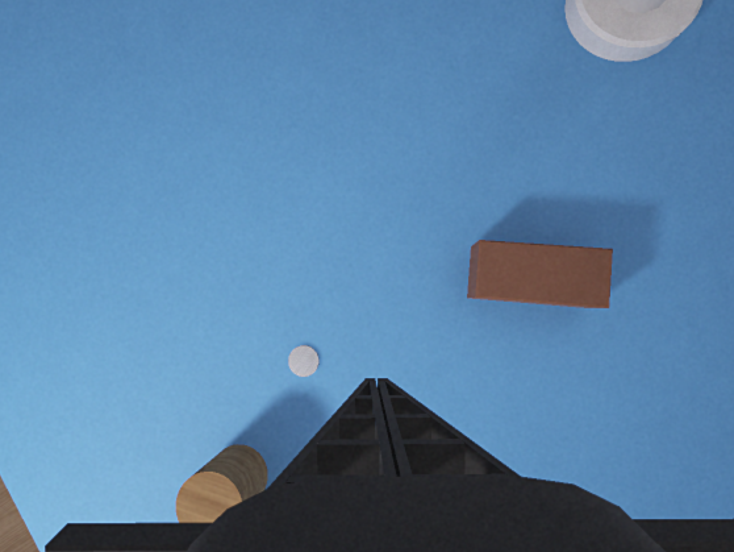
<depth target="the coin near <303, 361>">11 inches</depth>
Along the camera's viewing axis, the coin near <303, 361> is 11 inches out.
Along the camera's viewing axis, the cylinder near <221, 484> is 9 inches out.
